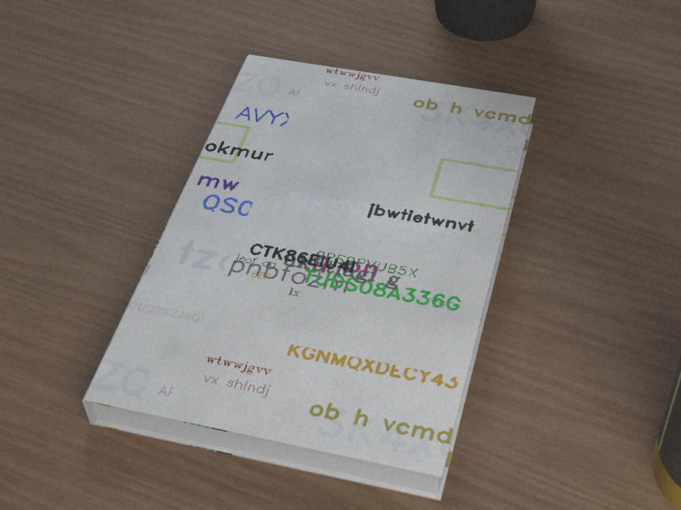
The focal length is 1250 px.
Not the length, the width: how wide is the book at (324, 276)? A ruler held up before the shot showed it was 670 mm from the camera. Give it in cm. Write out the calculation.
Distance ≈ 67.0 cm (as stated)
Edges: (166, 224), (488, 304)
Span in the image = √((488 − 166)² + (304 − 224)²) = 332 px
Real span = distance × span in the image ÷ focal length = 67.0 × 332 ÷ 1250 = 17.8 cm
